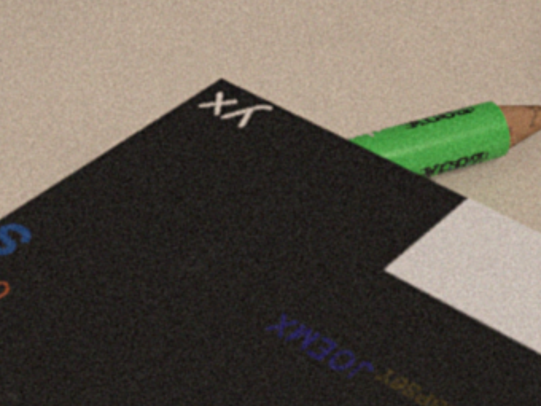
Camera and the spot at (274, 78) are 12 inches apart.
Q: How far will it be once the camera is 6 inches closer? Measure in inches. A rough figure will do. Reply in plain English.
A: That would be 6 inches.
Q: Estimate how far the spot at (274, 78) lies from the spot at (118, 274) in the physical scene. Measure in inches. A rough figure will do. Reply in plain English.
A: 4 inches
